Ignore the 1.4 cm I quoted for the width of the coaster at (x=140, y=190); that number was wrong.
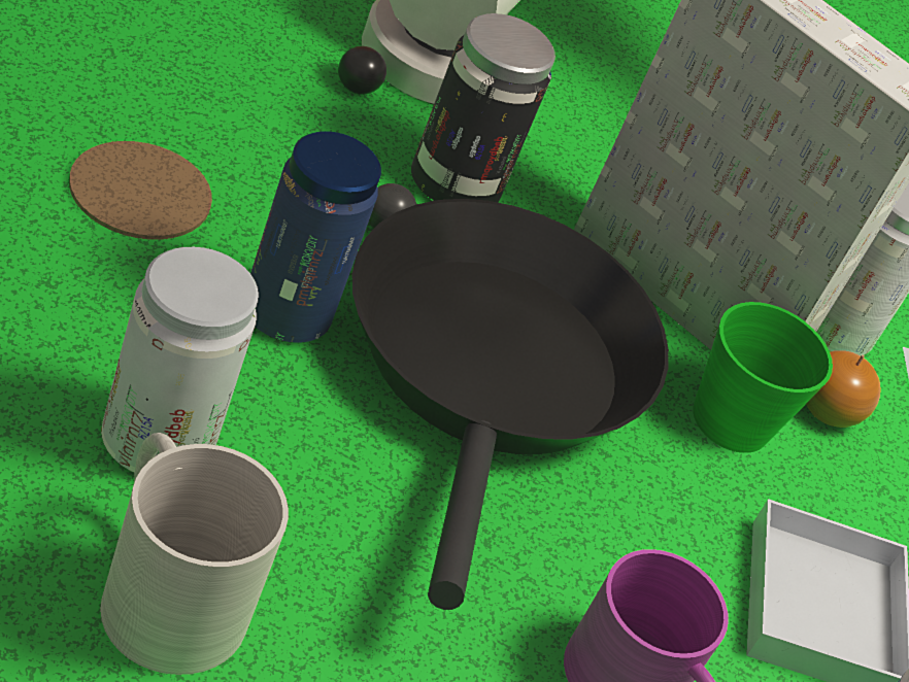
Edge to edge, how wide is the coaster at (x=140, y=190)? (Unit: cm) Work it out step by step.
Distance from the camera ≈ 126.1 cm
Opposite edges: (70, 172), (209, 207)
Size in pixels = sqrt((209 - 70)^2 + (207 - 172)^2) = 143 px
Focal length ≈ 1730 px
Actual size = distance from the camera * size in pixels / focal length = 126.1 * 143 / 1730 = 10.4 cm
